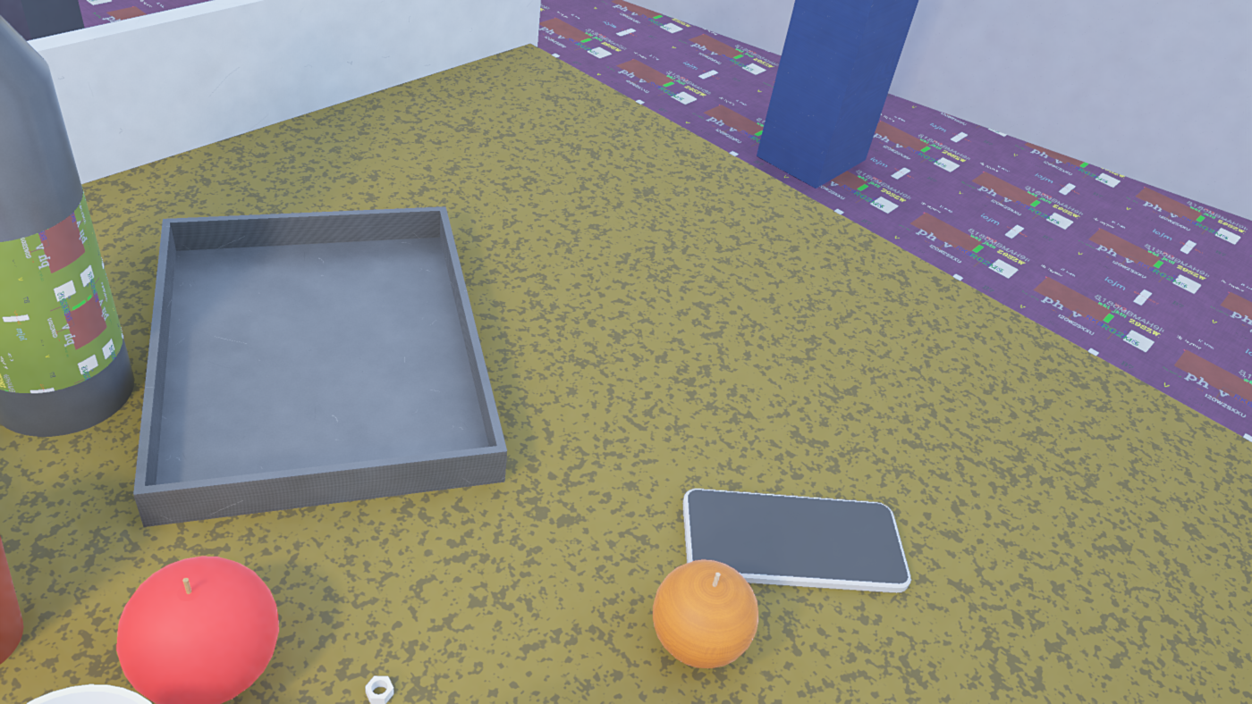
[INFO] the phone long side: 0.15 metres.
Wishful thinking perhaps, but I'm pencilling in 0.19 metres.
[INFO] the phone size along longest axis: 0.15 metres.
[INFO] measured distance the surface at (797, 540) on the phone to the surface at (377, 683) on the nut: 0.28 metres.
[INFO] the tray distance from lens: 0.72 metres.
